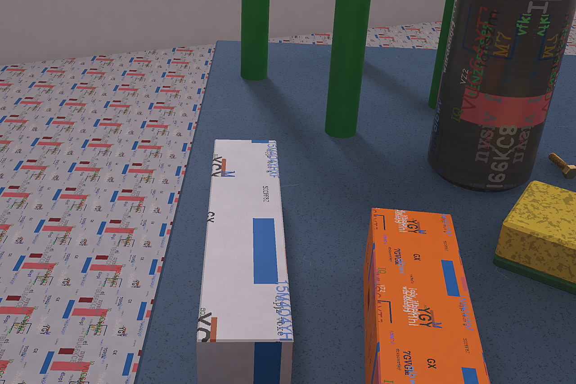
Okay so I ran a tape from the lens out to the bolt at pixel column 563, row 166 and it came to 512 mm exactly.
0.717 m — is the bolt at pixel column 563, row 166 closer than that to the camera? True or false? true
